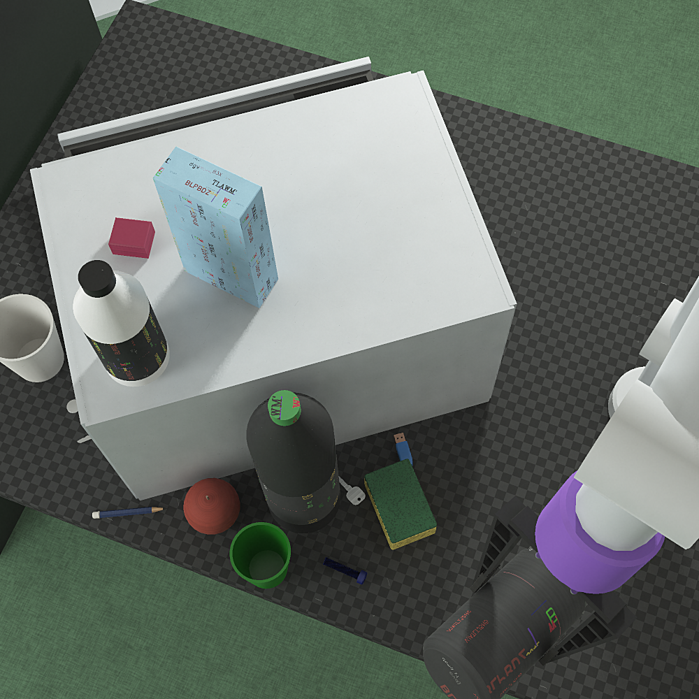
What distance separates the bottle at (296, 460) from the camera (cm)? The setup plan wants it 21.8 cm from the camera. 103.1 cm
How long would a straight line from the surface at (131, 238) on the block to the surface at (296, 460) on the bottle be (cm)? 28.9 cm
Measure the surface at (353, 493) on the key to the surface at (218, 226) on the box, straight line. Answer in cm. 44 cm
